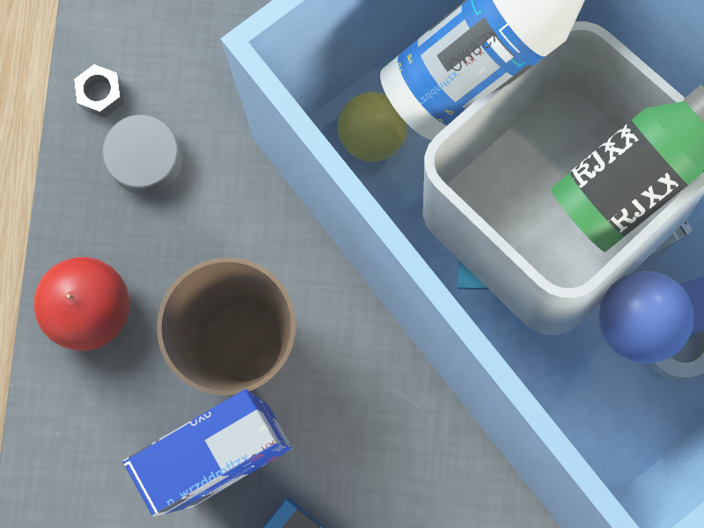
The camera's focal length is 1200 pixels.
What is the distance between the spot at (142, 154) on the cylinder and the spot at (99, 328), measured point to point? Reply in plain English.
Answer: Straight line: 13.6 cm.
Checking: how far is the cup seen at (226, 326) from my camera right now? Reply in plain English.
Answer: The depth is 87.9 cm.
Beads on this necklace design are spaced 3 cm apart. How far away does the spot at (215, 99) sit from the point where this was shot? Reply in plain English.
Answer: Somewhere near 91.2 cm.
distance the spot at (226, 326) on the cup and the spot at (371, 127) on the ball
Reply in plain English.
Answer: Just about 18 cm.
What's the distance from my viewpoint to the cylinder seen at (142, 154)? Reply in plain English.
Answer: It's 88 cm away.
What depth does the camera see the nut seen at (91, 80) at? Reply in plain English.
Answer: I'd say 90.5 cm.
